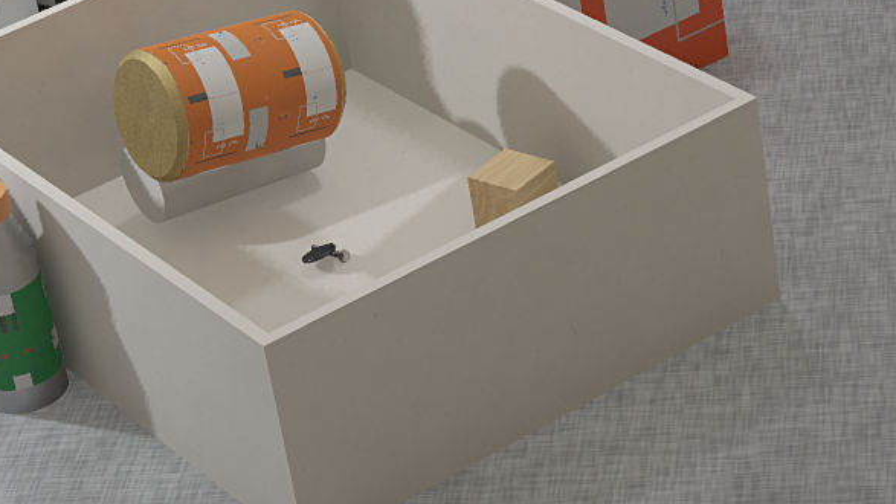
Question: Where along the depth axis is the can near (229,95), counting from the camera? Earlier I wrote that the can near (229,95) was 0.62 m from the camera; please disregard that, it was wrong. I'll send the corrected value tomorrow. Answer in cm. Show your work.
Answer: Actual span ~ 12.6 cm
Opposite edges: (118, 124), (342, 67)
Apparent span = sqrt((342 - 118)**2 + (124 - 67)**2) = 231 px
Focal length ~ 3220 px
Depth = focal length * actual span / apparent span = 3220 * 12.6 / 231 = 175.6 cm
